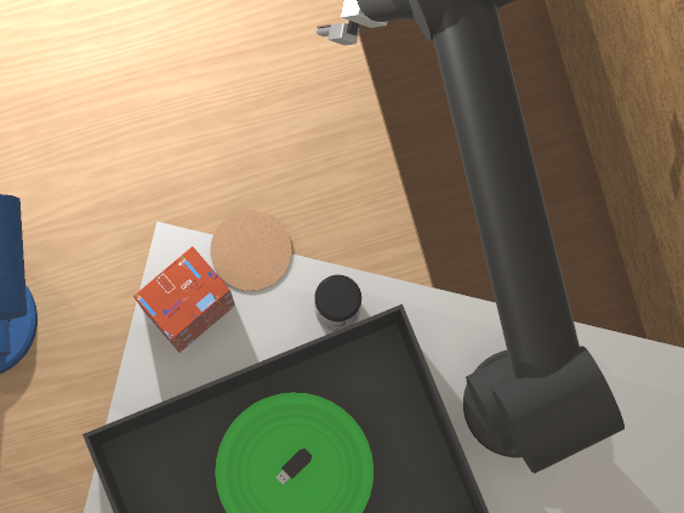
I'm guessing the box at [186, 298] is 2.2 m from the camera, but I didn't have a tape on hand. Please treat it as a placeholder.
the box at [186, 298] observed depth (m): 2.94
